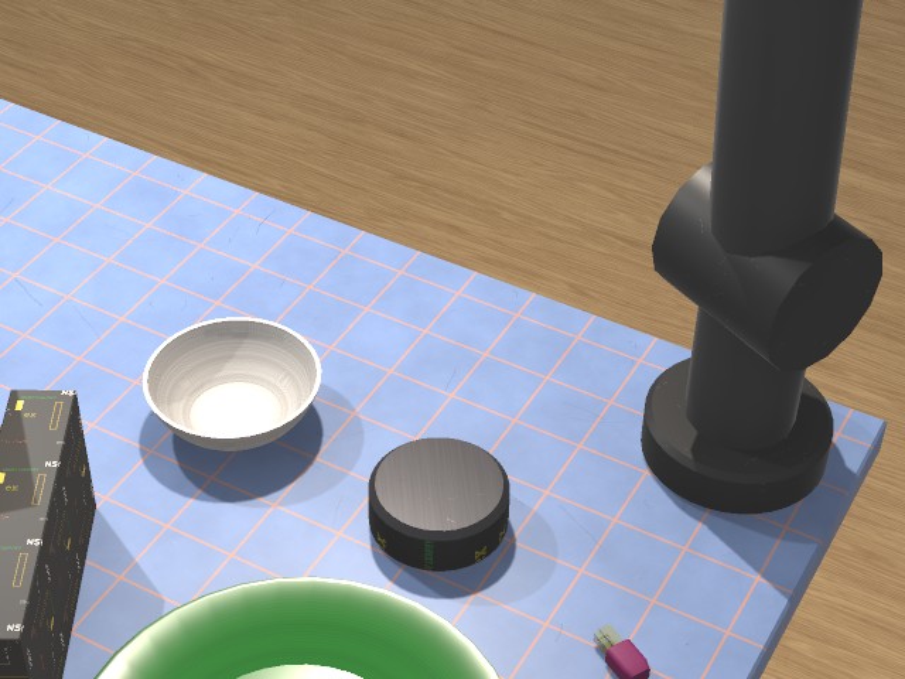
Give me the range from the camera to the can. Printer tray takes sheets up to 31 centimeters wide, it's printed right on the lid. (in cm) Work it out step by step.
True size ≈ 8.2 cm
Opposite edges: (369, 504), (508, 504)
Size in the image = 508 − 369 = 139 px
Focal length ≈ 1750 px
Depth = focal length × true size / size in the image = 1750 × 8.2 / 139 = 103.2 cm
